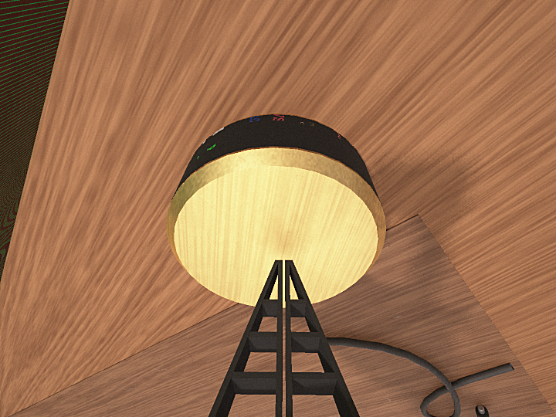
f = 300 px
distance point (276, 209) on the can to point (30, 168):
12 centimeters
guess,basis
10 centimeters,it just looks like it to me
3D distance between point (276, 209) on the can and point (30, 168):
12 centimeters
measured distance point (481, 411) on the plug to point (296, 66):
37 centimeters
